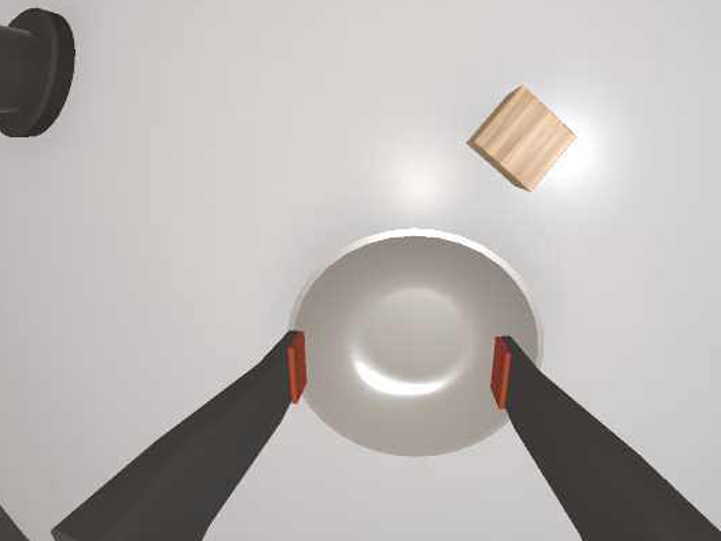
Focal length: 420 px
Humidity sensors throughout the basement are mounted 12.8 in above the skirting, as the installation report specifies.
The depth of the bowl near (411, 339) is 8.6 in.
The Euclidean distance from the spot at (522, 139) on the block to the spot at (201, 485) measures 6.4 in.
